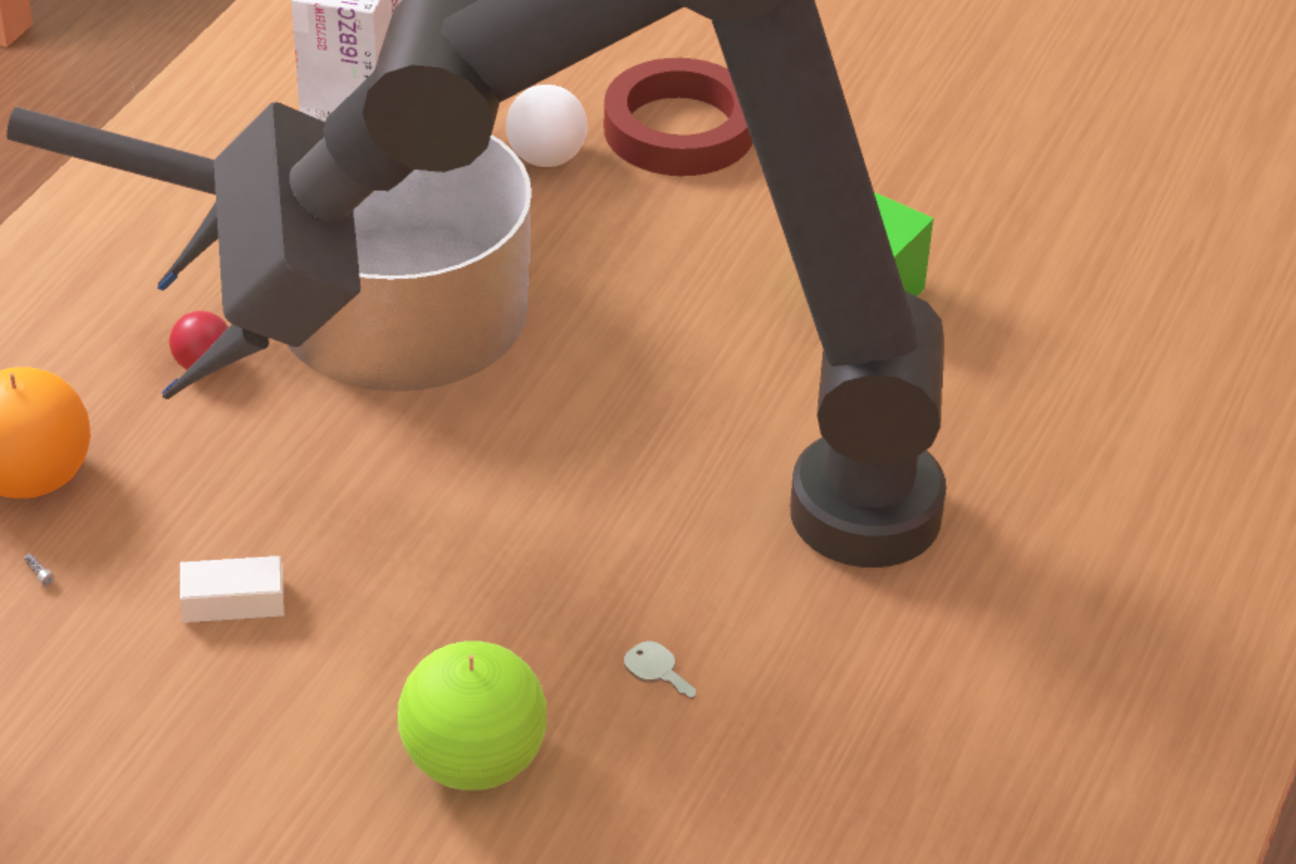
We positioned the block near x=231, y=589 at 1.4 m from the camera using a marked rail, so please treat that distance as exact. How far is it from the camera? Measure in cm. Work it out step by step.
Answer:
Distance from the camera = 140.0 cm (as stated)
Answer: 140.0 cm
